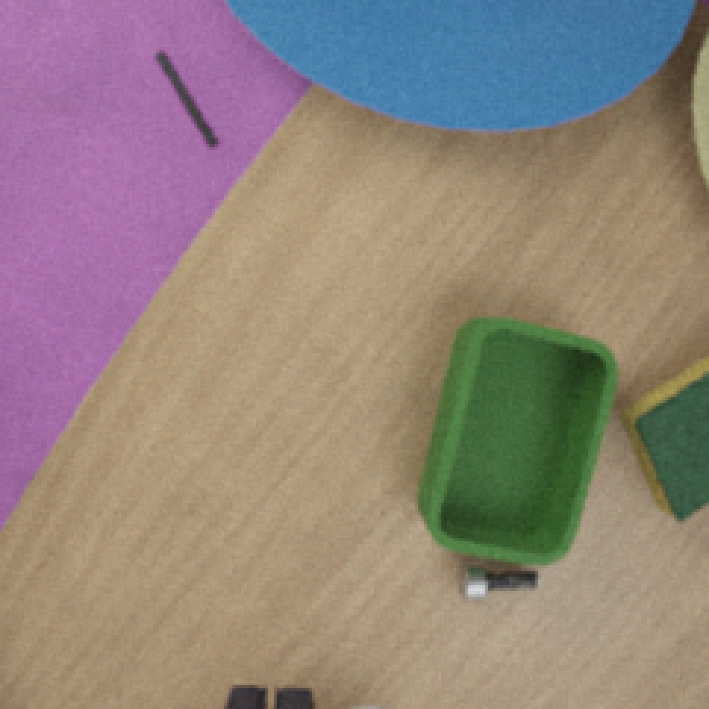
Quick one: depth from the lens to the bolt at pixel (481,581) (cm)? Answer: 31.6cm
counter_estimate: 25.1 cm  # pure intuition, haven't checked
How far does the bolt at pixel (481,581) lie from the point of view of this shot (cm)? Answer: 31.6cm
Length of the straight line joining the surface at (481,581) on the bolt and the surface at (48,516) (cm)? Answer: 21.1cm
